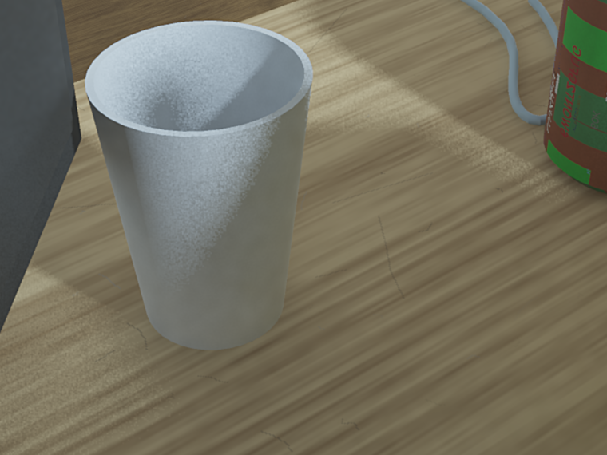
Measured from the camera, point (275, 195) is 42.8 cm away.
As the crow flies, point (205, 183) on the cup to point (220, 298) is 5.9 cm.
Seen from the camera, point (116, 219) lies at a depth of 53.9 cm.
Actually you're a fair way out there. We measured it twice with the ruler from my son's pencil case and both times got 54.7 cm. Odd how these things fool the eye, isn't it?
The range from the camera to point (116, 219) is 54.7 cm.
